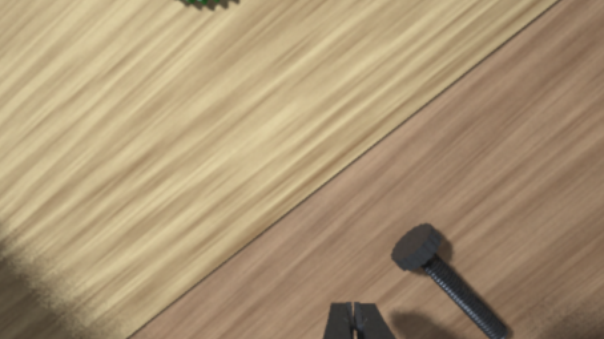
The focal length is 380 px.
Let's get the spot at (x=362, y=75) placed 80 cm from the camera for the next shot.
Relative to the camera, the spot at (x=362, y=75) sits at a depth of 17.3 cm.
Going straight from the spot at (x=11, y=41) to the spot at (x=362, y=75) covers 16.3 cm.
